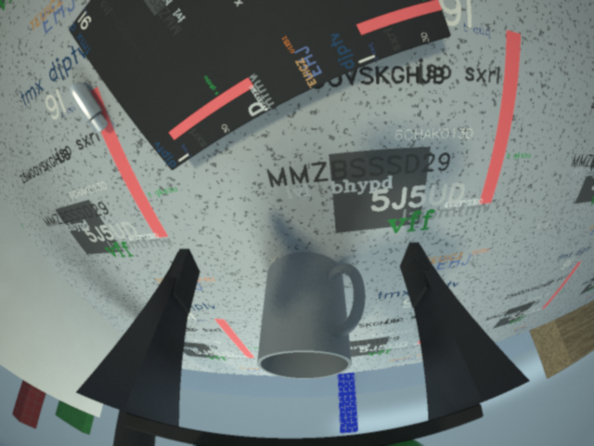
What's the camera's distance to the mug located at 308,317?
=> Around 0.2 m.
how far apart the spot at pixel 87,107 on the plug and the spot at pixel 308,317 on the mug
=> Around 0.25 m.
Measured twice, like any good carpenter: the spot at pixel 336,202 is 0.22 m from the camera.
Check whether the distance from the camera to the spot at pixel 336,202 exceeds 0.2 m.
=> Yes.
